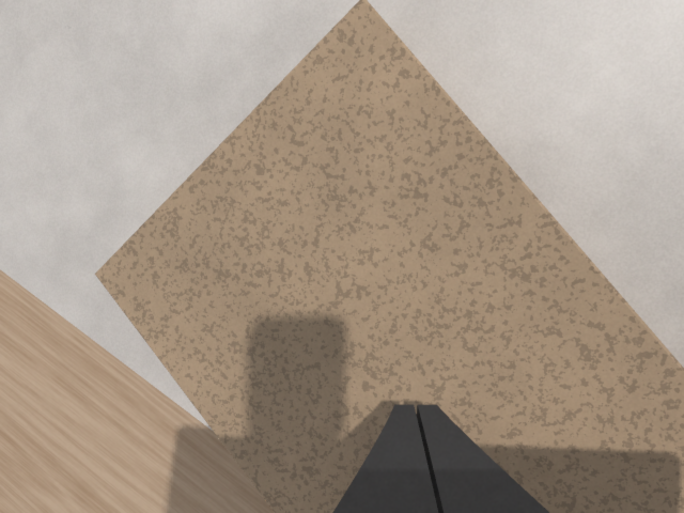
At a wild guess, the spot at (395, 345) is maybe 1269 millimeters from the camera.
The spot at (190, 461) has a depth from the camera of 206 millimeters.
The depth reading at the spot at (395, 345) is 148 millimeters.
